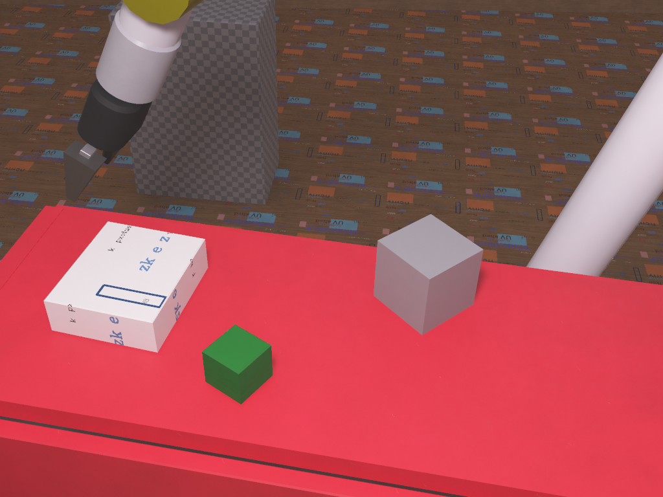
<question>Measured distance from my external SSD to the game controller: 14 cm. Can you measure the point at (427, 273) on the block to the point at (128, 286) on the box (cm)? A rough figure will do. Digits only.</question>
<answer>19</answer>
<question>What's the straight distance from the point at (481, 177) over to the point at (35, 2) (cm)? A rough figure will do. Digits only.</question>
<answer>236</answer>
